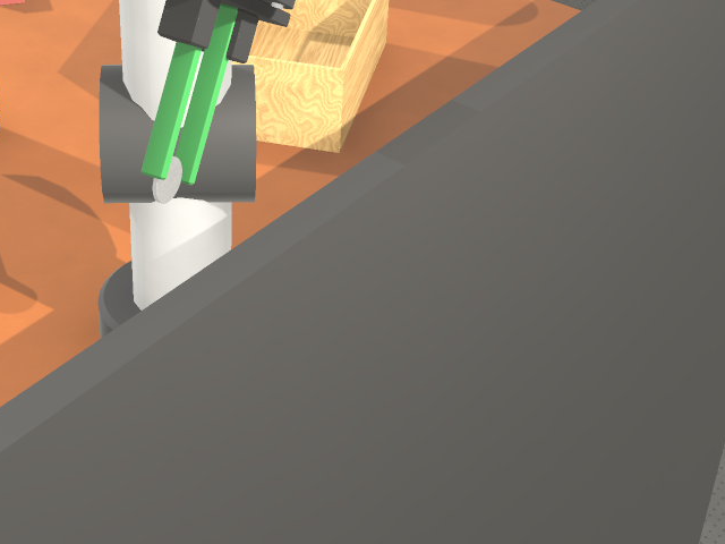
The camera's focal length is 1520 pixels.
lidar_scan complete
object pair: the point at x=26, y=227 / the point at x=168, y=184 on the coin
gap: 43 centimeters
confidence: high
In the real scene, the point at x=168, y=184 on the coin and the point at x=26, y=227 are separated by 43 centimeters, point to point.
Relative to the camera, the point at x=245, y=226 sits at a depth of 89.4 centimeters.
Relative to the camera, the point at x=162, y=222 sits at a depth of 73.6 centimeters.
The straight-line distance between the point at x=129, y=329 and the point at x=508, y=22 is 67.6 centimeters.
